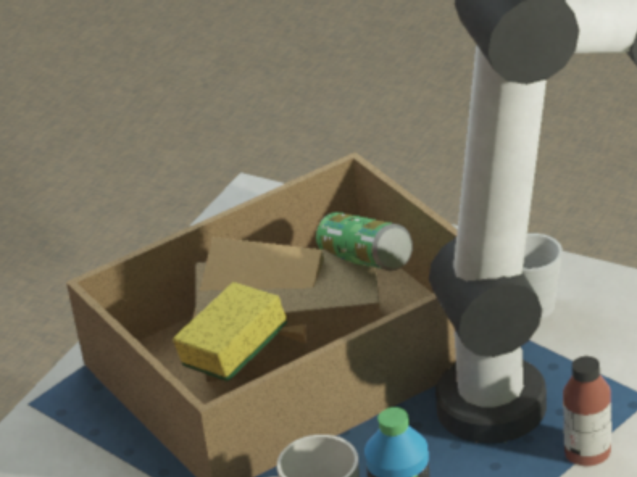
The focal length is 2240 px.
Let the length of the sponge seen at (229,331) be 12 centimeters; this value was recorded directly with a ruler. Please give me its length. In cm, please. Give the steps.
Real size: about 12.0 cm, as given
Answer: 12.0 cm
